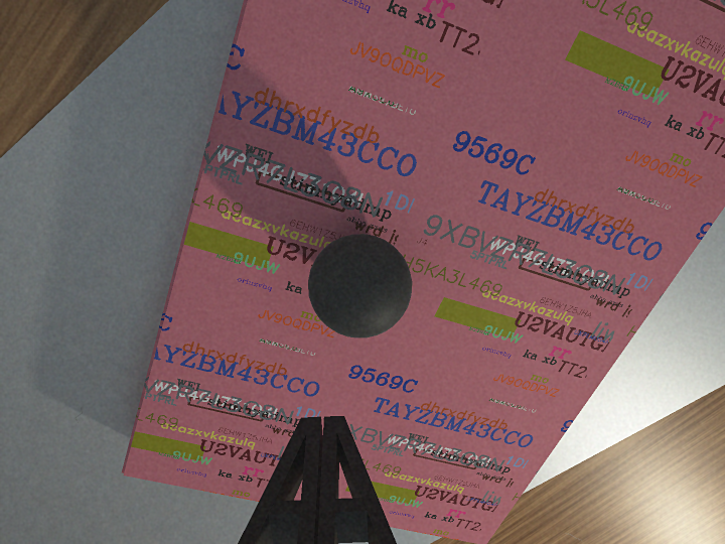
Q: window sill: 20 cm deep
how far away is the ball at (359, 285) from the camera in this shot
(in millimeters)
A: Approximately 153 mm.
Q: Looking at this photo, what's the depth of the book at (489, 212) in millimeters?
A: Approximately 176 mm.
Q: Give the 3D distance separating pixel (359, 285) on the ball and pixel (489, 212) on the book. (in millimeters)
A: Approximately 50 mm.
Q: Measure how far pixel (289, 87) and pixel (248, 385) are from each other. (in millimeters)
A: Approximately 101 mm.
